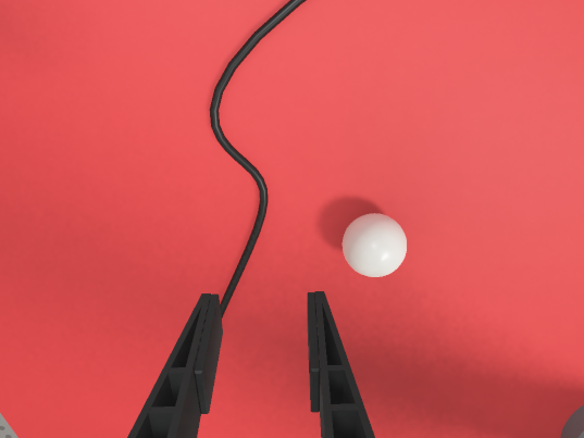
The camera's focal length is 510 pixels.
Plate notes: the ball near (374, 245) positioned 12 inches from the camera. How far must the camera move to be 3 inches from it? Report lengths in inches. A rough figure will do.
9 inches
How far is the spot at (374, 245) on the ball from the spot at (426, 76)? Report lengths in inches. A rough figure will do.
4 inches
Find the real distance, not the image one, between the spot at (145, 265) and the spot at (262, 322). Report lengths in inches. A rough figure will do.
4 inches
